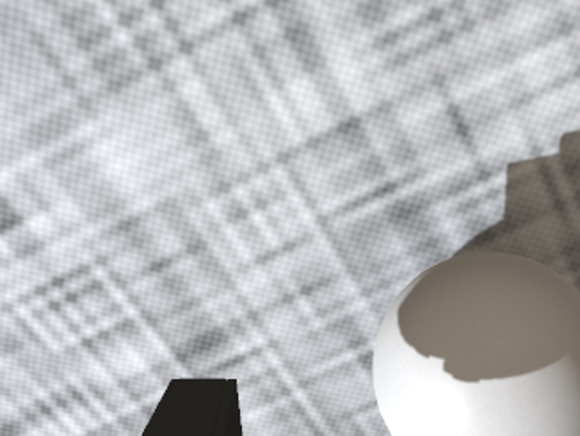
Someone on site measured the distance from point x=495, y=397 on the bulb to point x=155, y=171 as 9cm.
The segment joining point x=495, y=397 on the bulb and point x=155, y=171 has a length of 9cm.
